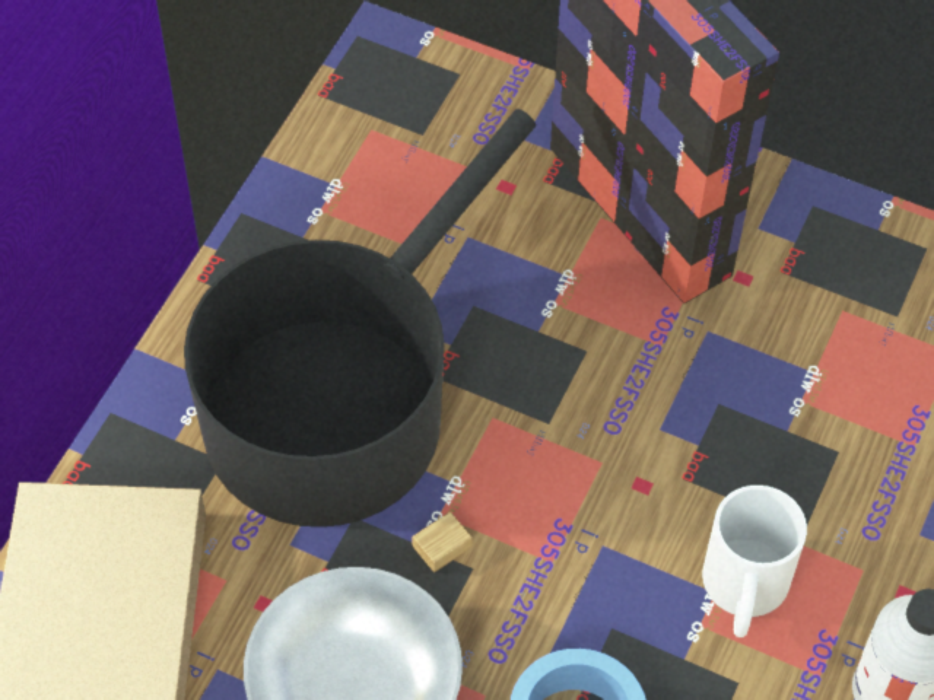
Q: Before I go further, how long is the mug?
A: 0.11 m
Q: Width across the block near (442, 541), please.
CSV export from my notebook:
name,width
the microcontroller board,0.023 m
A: 0.04 m
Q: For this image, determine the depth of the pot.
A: 1.73 m
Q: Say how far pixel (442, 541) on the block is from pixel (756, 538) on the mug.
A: 0.25 m
